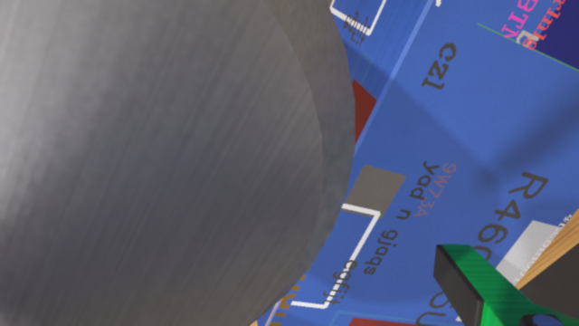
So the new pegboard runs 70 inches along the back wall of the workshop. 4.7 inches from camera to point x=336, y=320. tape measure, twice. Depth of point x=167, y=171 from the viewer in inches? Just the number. 1
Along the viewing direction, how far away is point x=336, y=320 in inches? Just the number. 4.7
